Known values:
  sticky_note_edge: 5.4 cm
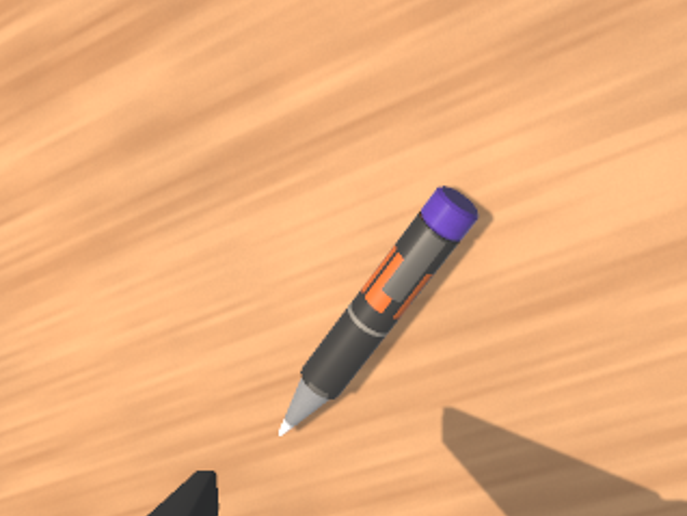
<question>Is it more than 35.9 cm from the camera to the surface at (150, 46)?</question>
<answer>no</answer>
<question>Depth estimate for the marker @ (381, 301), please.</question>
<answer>Maybe 22.1 cm.</answer>
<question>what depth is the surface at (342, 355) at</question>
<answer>22.9 cm, roughly.</answer>
